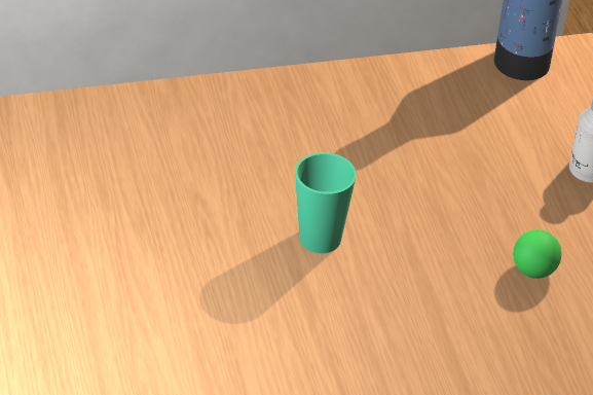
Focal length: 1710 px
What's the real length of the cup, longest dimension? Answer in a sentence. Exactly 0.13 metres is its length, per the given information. It's 0.13 metres long.
